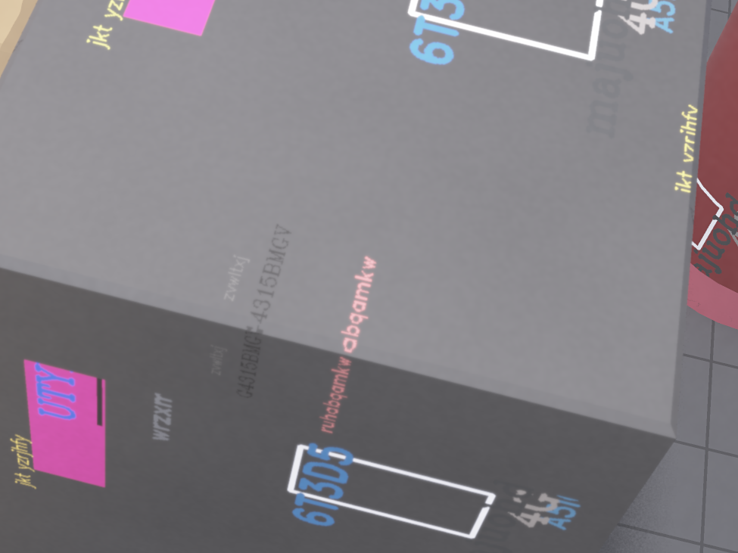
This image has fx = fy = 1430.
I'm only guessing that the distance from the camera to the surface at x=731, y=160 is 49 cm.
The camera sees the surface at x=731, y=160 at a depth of 35.8 cm.
